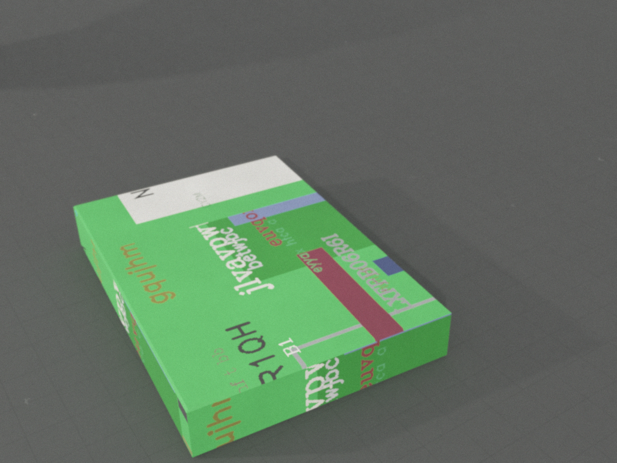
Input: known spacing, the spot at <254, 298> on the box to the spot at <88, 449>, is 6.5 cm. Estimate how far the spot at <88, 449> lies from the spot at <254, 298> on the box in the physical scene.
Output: 6.5 cm
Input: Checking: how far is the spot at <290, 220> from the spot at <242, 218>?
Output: 1.7 cm
